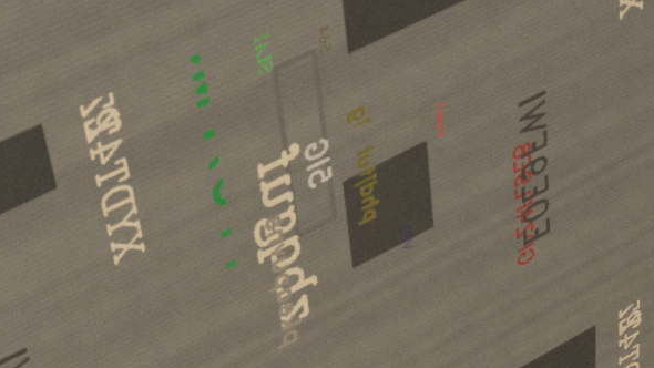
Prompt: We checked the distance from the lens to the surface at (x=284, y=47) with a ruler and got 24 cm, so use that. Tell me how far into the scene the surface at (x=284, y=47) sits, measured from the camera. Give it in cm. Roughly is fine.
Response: 24 cm.

